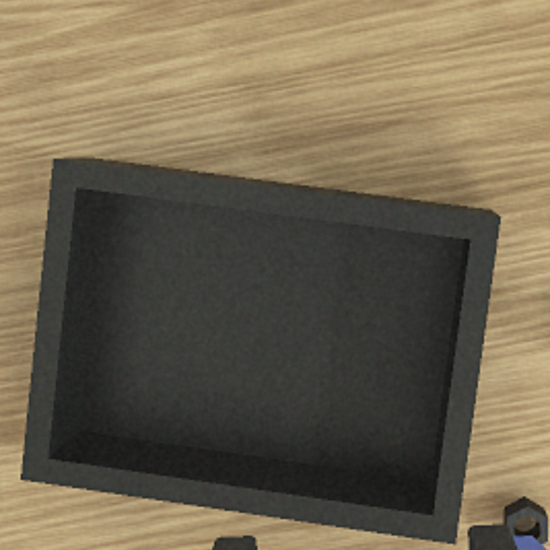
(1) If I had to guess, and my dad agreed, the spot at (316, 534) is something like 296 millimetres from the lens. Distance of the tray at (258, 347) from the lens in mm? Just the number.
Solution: 239
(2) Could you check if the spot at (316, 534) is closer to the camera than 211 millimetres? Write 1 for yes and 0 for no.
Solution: 0
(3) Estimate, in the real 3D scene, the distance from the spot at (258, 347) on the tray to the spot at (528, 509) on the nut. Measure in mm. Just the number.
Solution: 99
